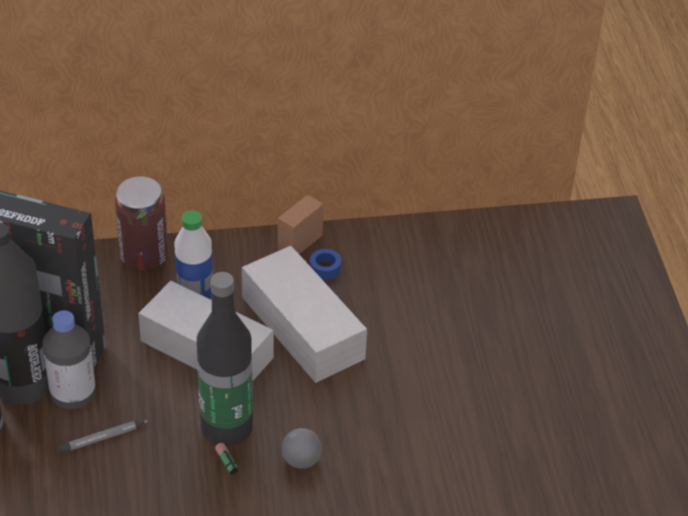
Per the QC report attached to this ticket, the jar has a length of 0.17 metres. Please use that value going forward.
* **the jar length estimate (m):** 0.17
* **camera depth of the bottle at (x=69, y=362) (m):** 2.71
